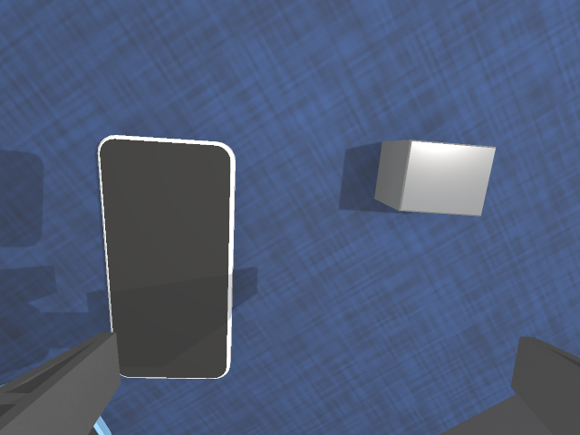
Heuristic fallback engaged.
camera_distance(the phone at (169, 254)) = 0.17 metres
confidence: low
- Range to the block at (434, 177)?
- Roughly 0.147 metres.
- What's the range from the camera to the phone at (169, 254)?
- Roughly 0.179 metres.
